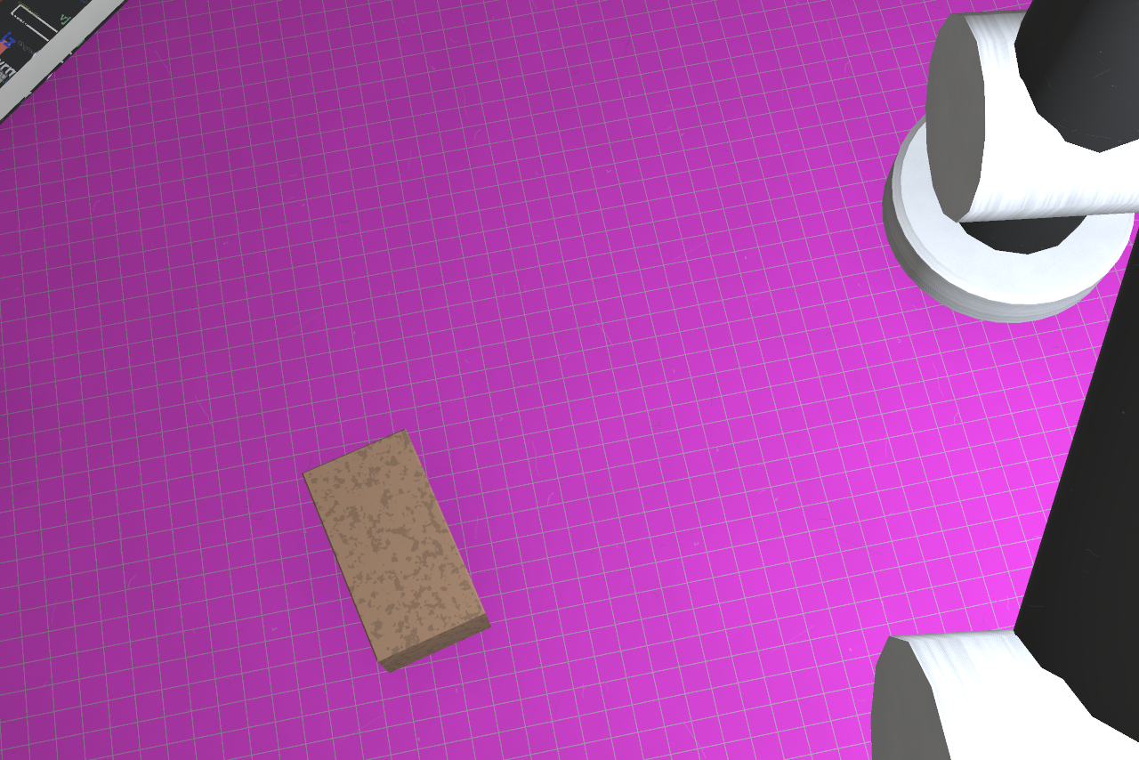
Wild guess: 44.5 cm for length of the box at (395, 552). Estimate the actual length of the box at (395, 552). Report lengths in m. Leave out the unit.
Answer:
0.108
